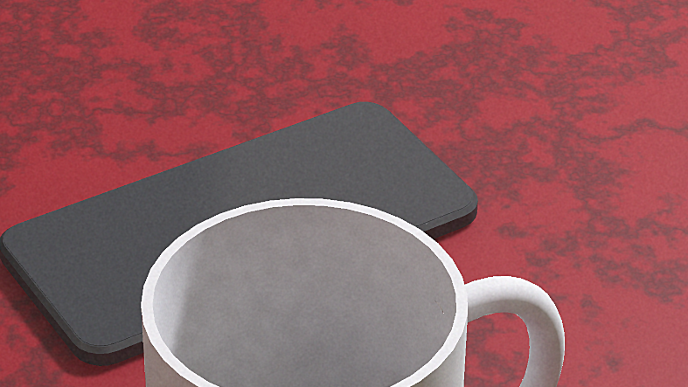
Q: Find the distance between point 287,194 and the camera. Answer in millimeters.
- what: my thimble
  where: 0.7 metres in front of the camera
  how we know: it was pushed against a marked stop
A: 814 millimetres
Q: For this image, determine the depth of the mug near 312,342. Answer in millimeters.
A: 696 millimetres
